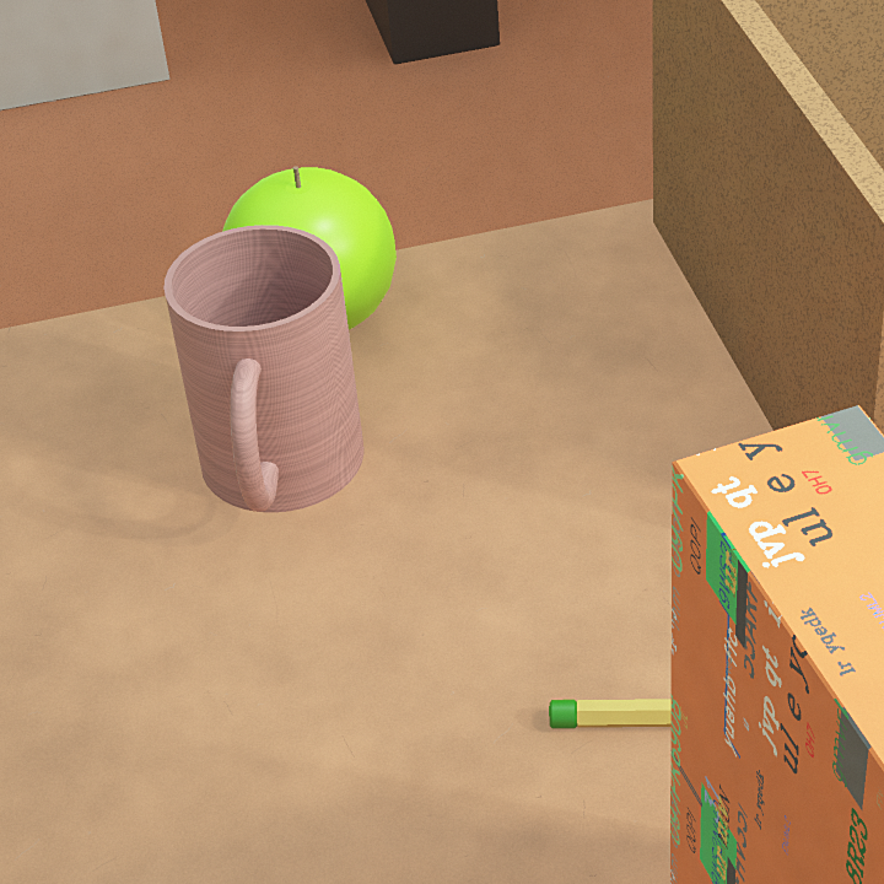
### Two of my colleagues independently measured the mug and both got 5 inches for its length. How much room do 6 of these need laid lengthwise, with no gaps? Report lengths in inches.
30 inches

